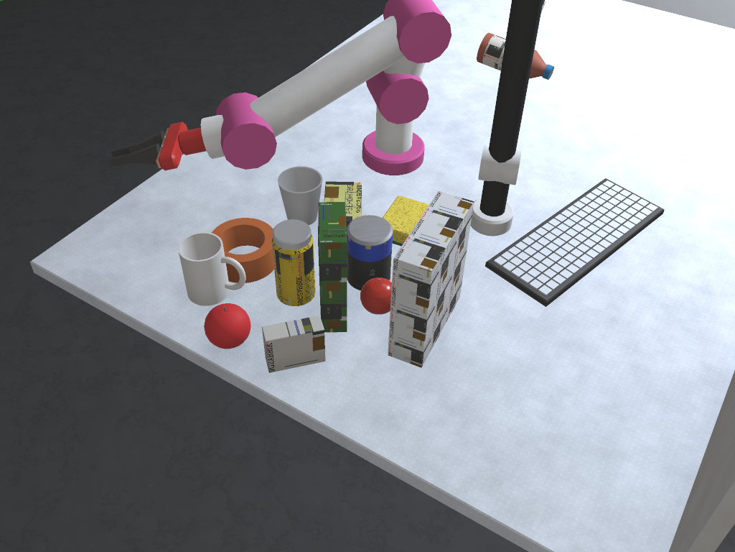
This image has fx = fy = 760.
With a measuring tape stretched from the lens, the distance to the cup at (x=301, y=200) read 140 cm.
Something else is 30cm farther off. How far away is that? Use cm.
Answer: 170
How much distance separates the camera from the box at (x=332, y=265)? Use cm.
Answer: 115.5
